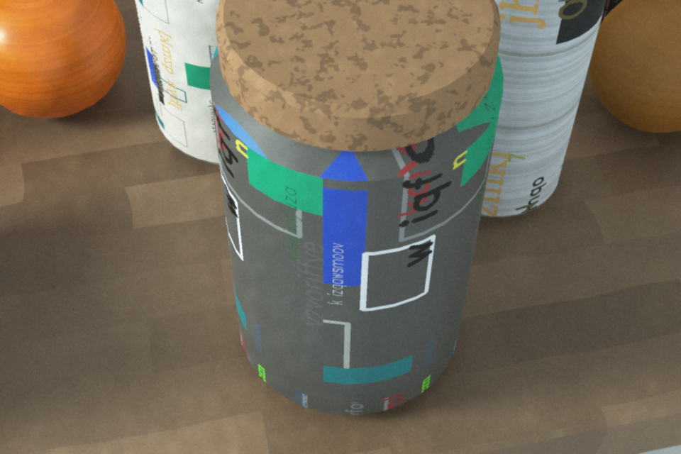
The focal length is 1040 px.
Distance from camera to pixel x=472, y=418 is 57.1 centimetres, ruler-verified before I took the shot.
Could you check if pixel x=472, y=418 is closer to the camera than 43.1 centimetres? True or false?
False
